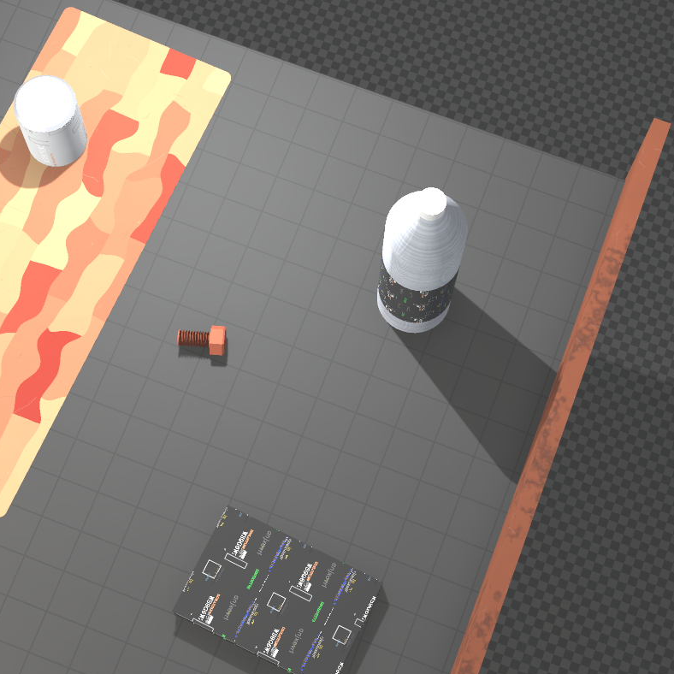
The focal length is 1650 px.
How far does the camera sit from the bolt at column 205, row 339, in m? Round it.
1.9 m
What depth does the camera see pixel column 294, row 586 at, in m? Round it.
1.9 m
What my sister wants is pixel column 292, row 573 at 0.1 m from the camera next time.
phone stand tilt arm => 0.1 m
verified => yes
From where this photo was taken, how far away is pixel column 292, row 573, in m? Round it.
1.9 m
